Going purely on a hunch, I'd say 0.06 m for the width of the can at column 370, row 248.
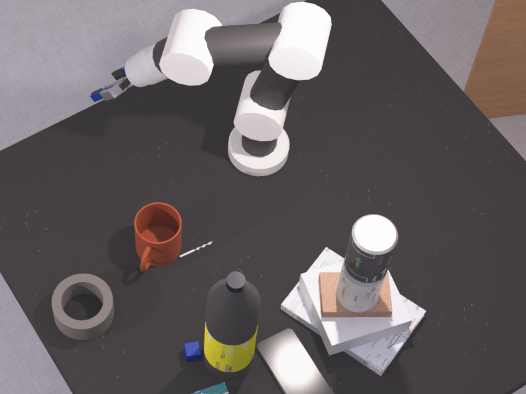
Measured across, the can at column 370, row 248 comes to 0.07 m.
